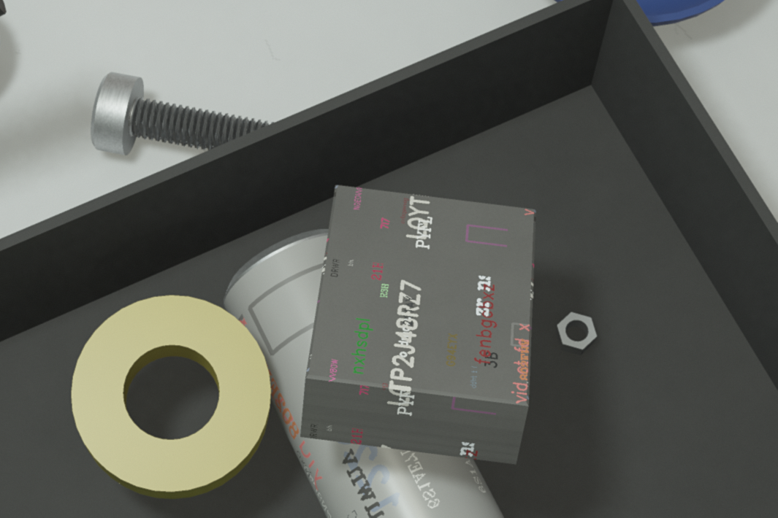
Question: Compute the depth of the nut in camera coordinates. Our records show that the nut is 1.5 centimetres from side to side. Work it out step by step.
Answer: Physical span = 1.5 cm (your figure)
Edges: (556, 328), (594, 339)
Apparent span = sqrt((594 - 556)^2 + (339 - 328)^2) = 40 px
Focal length: about 1840 px
Depth = focal length * physical span / apparent span = 1840 * 1.5 / 40 = 69.0 cm
